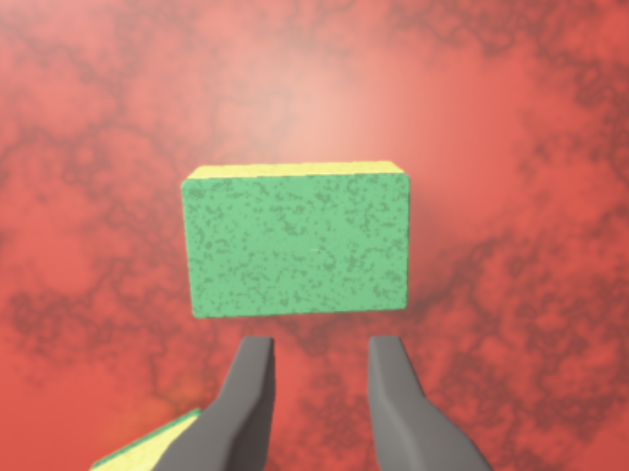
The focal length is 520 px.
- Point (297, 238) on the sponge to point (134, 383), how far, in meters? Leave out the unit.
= 0.124
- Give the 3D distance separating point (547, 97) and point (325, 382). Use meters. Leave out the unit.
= 0.175
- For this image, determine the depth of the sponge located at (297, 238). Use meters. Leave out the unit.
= 0.207
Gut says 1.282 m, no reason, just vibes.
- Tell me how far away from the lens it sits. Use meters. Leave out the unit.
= 0.207
